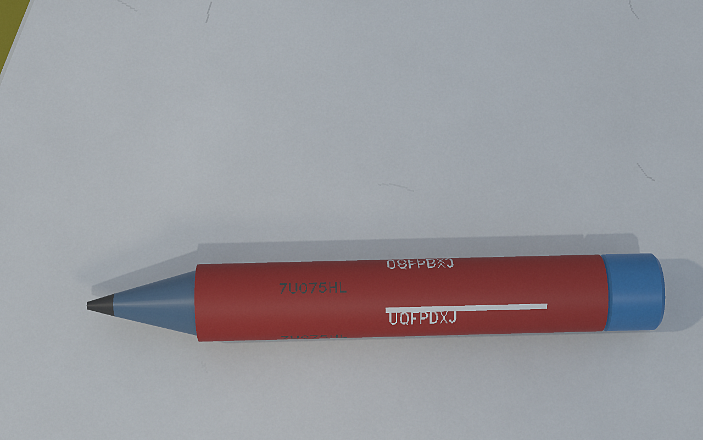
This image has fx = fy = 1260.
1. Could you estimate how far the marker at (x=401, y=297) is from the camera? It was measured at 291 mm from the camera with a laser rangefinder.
291 mm
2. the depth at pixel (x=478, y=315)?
292 mm
